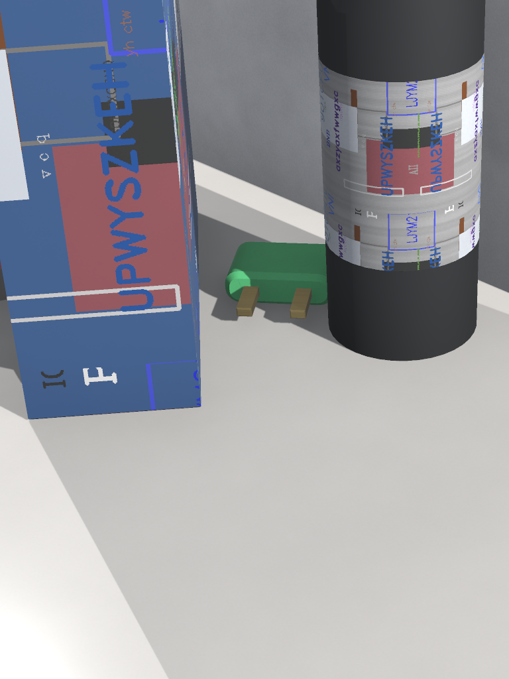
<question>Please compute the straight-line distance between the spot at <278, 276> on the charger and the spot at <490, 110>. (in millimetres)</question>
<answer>Roughly 109 millimetres.</answer>
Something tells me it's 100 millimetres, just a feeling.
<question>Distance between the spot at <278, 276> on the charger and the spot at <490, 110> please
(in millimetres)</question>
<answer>Roughly 109 millimetres.</answer>
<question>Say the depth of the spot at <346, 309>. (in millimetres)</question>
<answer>Roughly 552 millimetres.</answer>
